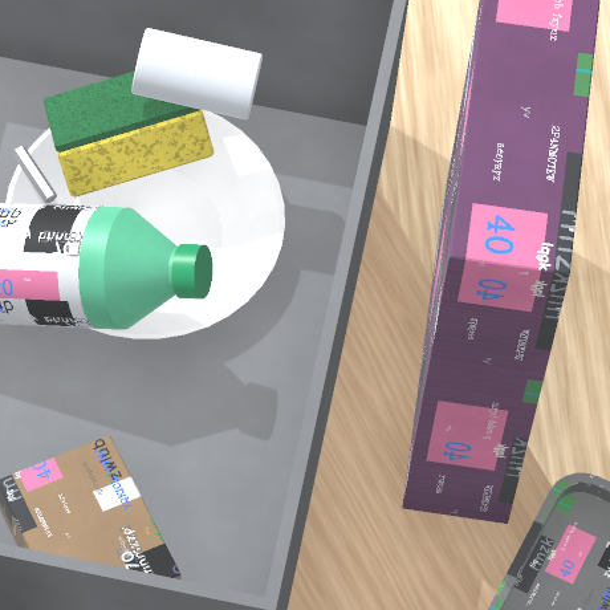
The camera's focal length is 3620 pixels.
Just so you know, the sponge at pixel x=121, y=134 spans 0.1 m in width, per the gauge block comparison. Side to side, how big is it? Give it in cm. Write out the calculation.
True size = 10.0 cm, as given
There's nothing to calculate: the width is 10.0 cm.
